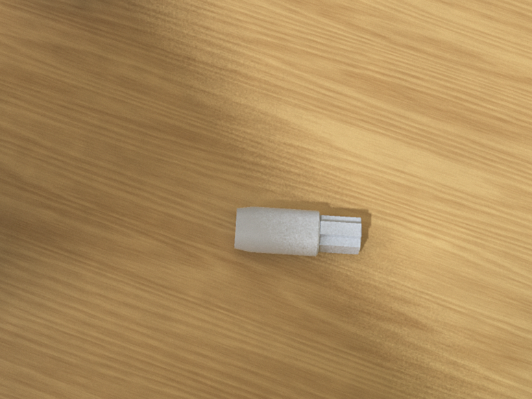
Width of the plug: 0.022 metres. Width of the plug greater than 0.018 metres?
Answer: Yes.
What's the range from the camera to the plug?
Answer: The camera is 0.665 metres from the plug.
